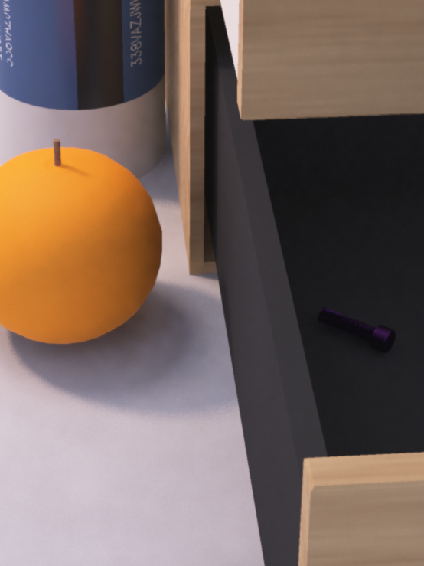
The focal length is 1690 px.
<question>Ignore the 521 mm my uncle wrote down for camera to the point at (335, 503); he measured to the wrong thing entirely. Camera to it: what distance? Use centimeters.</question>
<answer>40 centimetres</answer>
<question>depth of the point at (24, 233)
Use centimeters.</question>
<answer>59.2 centimetres</answer>
